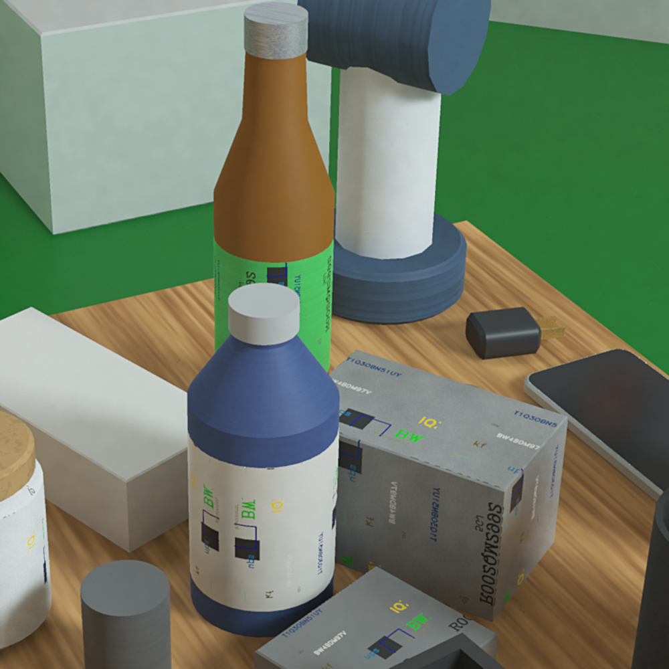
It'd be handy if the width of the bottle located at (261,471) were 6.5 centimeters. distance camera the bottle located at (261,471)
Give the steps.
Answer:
Actual span ~ 6.5 cm
Endpoints: (188, 460), (337, 460)
Span in the image = 337 - 188 = 149 px
Focal length ~ 1720 px
Depth = focal length * actual span / span in the image = 1720 * 6.5 / 149 = 75.0 cm
